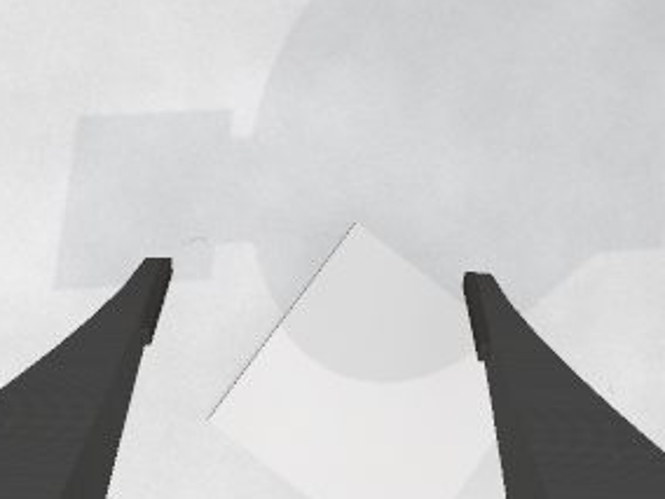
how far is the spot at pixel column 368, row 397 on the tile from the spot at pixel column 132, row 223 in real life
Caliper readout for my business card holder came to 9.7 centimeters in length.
6.3 centimeters

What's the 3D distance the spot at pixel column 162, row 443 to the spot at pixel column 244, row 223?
4.9 centimeters

